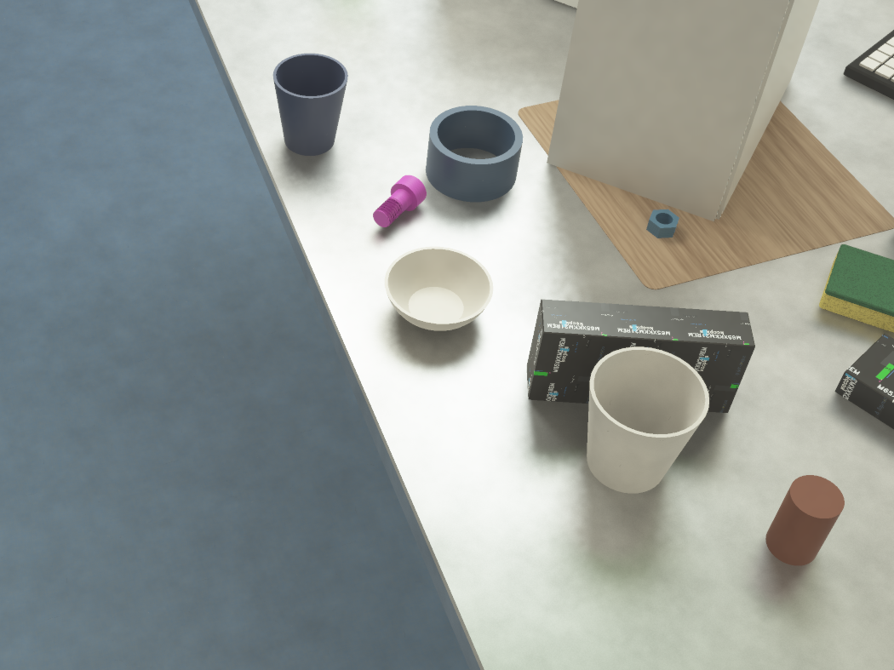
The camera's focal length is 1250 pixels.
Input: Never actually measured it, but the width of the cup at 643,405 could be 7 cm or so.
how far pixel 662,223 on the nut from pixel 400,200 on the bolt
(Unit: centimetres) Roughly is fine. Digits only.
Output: 26
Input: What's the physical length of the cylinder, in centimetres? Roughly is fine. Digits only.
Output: 7
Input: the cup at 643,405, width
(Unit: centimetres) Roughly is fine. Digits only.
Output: 9
